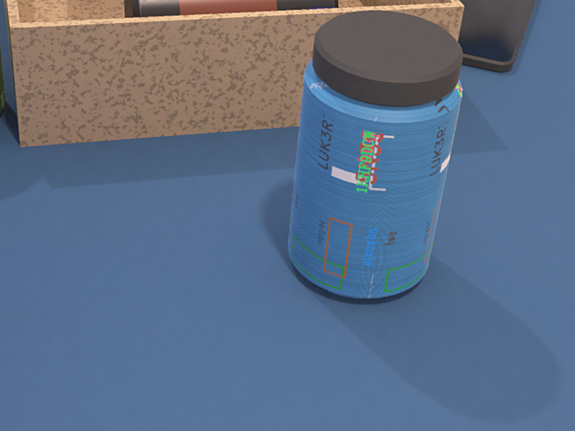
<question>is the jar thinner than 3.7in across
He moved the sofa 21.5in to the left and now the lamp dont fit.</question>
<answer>Yes.</answer>
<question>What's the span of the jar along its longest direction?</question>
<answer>About 5.4in.</answer>
